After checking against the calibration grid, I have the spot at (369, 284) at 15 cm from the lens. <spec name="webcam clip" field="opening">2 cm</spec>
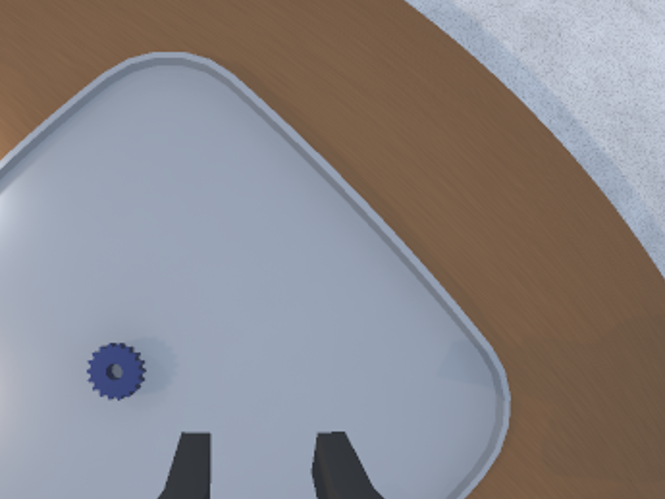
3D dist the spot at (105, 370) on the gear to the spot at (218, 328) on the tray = 4 cm
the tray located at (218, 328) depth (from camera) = 14 cm
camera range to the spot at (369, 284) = 15 cm
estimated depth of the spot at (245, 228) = 14 cm
